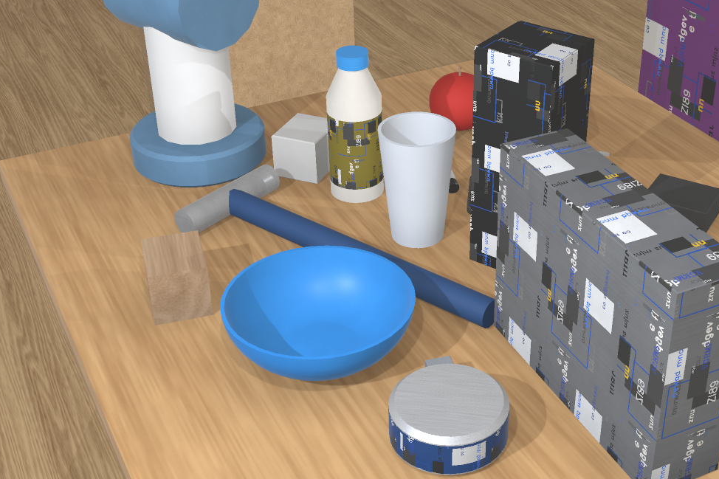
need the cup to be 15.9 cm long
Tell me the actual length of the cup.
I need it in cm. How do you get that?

Depth ≈ 98.7 cm
Opposite edges: (417, 111), (417, 247)
Size in pixels = 247 - 111 = 136 px
Focal length ≈ 1090 px
Actual size = depth · size in pixels / focal length = 98.7 · 136 / 1090 = 12.3 cm
